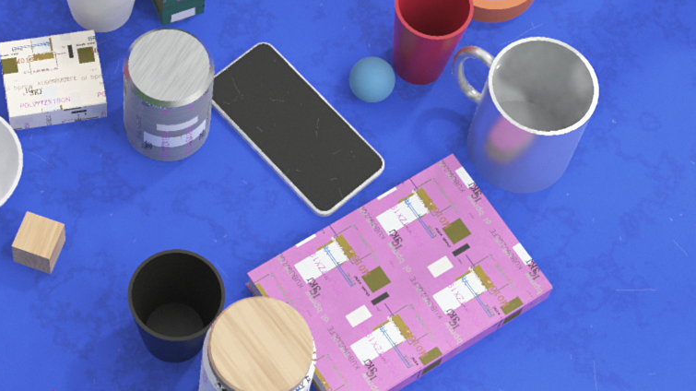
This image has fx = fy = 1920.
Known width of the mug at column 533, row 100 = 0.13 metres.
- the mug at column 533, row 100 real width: 0.13 metres
